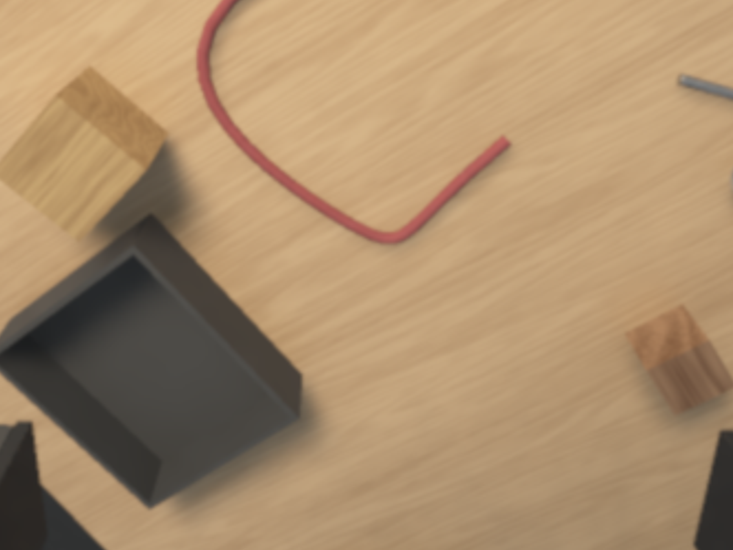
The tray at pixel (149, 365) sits 314 millimeters from the camera.
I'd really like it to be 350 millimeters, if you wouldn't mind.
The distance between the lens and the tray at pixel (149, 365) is 314 millimeters.
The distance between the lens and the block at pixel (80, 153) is 235 millimeters.
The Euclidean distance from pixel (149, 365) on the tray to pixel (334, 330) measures 76 millimeters.
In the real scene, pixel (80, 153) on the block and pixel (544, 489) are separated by 238 millimeters, point to point.
